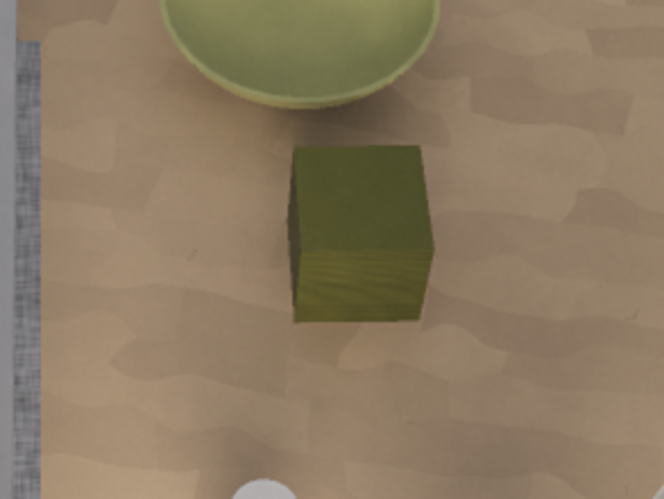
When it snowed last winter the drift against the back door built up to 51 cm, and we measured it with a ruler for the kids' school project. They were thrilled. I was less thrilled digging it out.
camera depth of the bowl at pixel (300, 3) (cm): 85.2
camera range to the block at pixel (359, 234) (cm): 70.4
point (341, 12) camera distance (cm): 85.1
